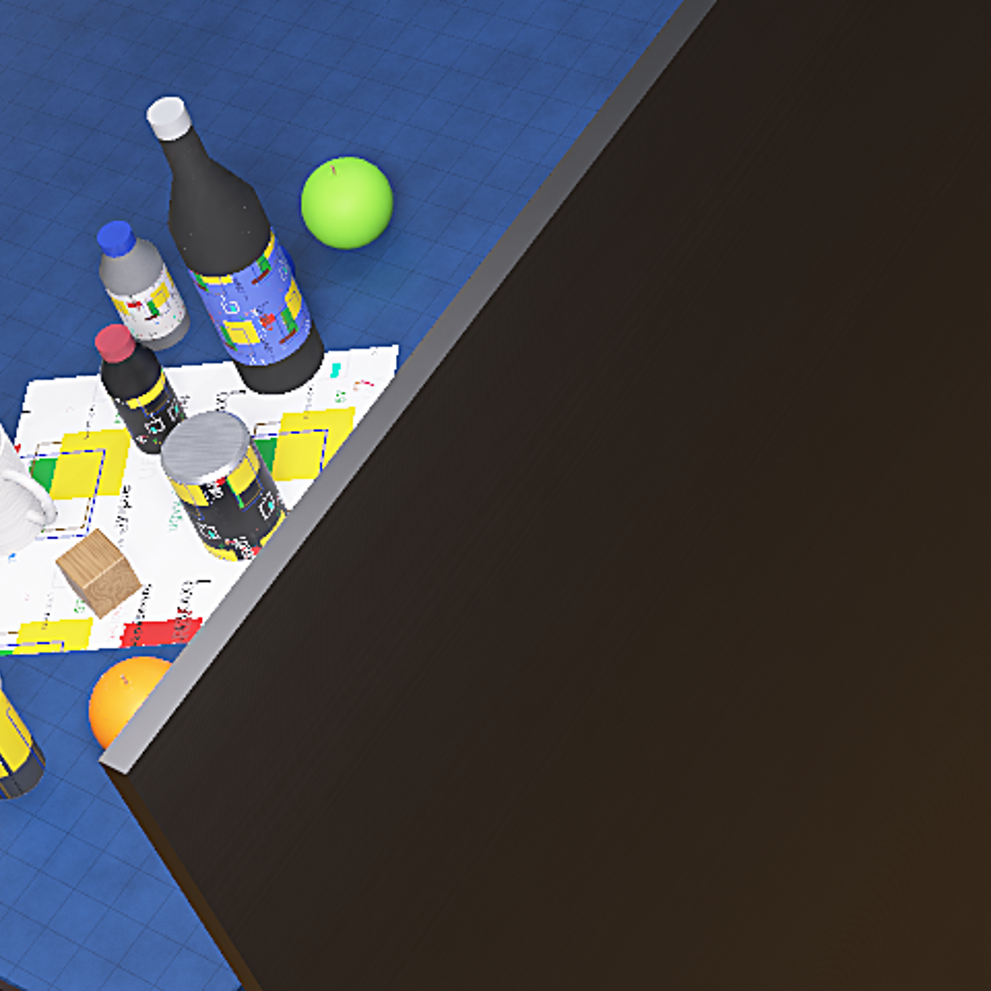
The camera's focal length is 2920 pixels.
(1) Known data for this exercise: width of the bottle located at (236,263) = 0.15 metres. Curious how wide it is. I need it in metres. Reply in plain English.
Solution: Edge to edge, the bottle located at (236,263) spans 0.15 metres.
